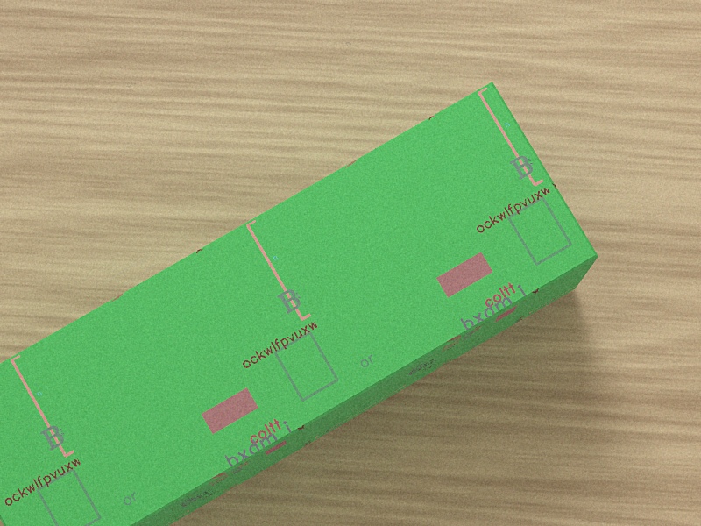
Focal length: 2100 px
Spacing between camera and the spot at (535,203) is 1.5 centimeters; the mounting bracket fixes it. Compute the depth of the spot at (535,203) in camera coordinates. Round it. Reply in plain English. 1.5 centimeters can't be right. It looks like about 64 centimeters.
